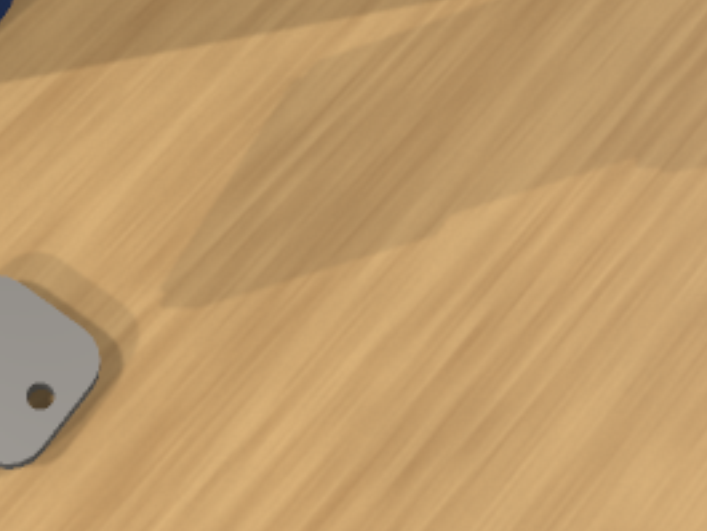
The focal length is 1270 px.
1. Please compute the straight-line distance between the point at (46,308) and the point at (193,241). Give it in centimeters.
2.5 centimeters.
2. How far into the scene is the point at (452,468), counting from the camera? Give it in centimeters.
18.5 centimeters.
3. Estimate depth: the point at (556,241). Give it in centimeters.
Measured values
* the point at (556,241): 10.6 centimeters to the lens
10.6 centimeters.
